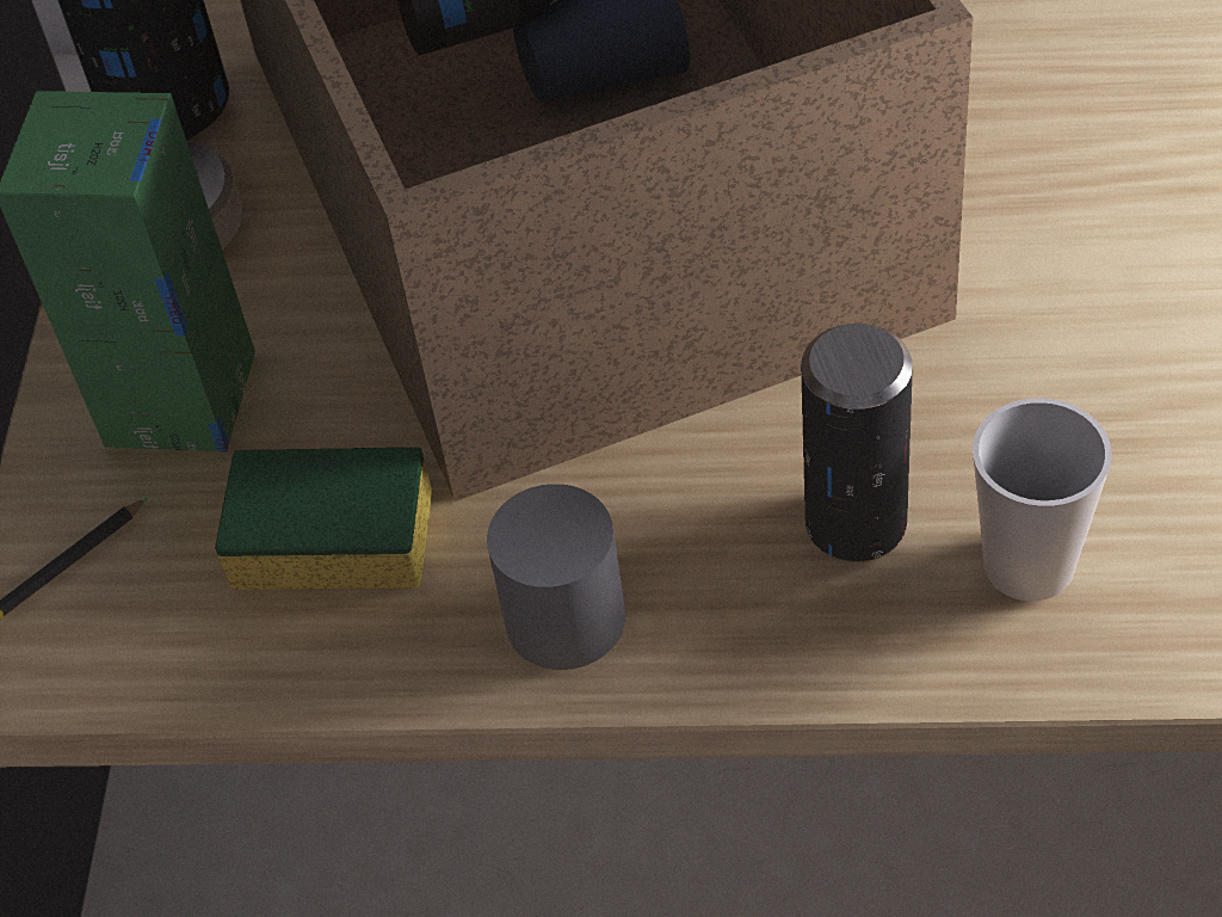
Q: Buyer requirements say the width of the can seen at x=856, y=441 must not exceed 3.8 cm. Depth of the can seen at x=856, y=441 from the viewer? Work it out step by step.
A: Real size ≈ 5.2 cm
Endpoints: (803, 442), (909, 442)
Apparent size = 909 - 803 = 106 px
Focal length ≈ 2190 px
Depth = focal length × real size / apparent size = 2190 × 5.2 / 106 = 107.4 cm
